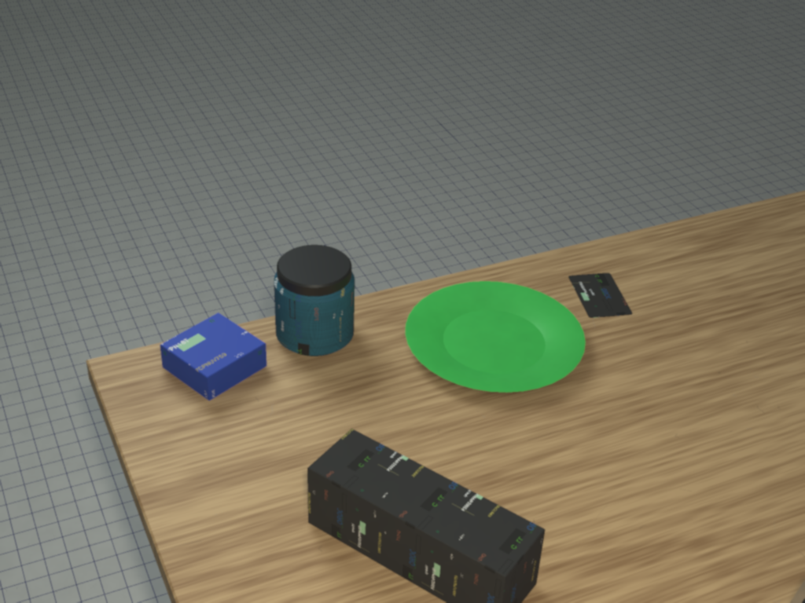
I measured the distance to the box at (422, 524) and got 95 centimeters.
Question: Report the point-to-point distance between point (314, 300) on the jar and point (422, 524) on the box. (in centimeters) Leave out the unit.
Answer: 31

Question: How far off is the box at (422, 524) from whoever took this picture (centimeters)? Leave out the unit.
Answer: 95

